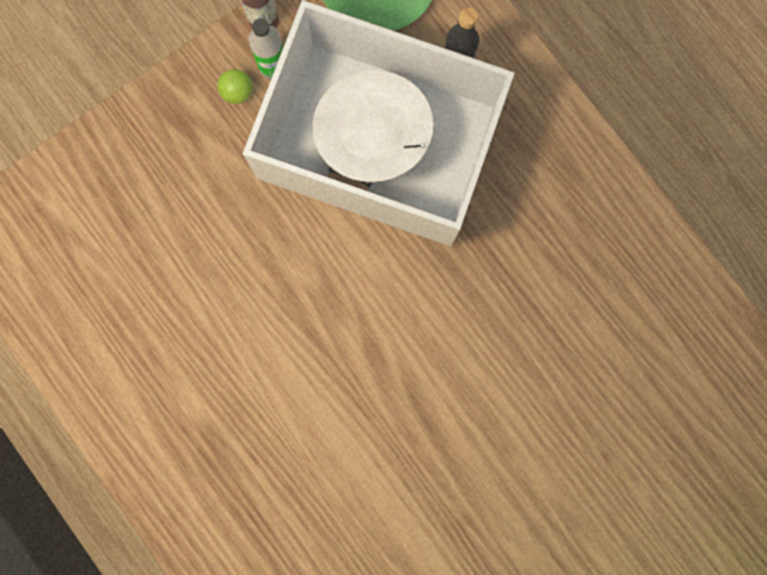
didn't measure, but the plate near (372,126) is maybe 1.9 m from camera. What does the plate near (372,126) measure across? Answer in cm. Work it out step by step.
Distance from the camera ≈ 152.7 cm
Edges: (313, 126), (432, 126)
Apparent size = 432 − 313 = 119 px
Focal length ≈ 830 px
True size = distance from the camera × apparent size / focal length = 152.7 × 119 / 830 = 21.9 cm
